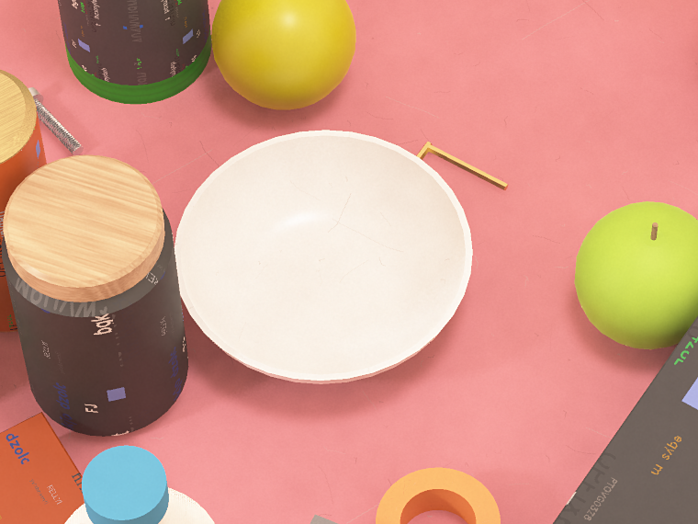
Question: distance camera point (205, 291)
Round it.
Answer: Roughly 50 inches.

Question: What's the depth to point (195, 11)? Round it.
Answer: Roughly 52 inches.

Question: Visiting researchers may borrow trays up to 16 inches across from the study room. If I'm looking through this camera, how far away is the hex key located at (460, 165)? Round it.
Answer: Roughly 52 inches.

